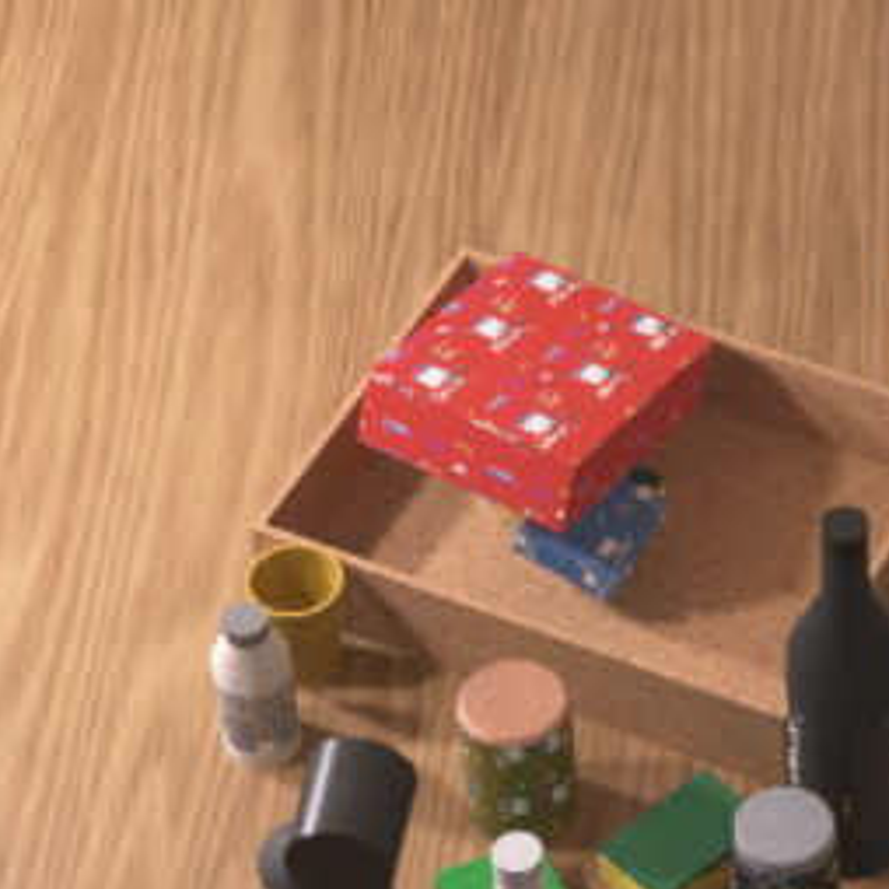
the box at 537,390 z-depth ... 308 cm
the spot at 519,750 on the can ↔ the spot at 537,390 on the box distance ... 28 cm
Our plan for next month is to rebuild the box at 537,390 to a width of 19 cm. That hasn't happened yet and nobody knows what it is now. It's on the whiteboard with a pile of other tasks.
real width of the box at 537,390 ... 18 cm
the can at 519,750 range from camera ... 294 cm
